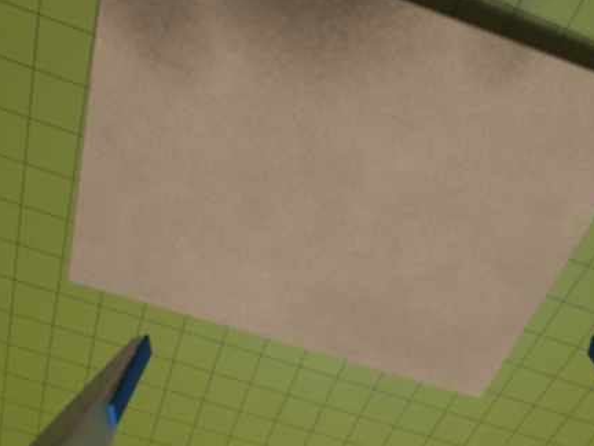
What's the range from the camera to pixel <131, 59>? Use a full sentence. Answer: The depth at pixel <131, 59> is 0.224 meters.
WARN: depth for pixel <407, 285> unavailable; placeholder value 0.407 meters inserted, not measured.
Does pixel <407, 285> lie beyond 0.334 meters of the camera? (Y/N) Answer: N
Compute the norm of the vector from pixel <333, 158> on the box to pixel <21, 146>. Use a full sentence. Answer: The direct distance between pixel <333, 158> on the box and pixel <21, 146> works out to 0.154 meters.
